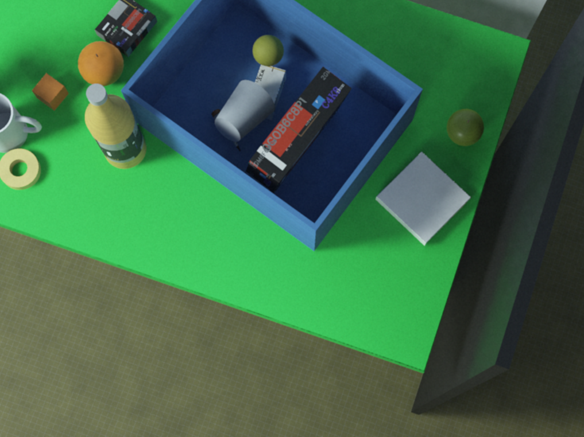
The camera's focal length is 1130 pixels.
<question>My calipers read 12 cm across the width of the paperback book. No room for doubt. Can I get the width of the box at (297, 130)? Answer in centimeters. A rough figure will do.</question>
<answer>6 cm.</answer>
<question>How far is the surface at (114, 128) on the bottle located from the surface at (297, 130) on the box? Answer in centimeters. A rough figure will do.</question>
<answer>30 cm.</answer>
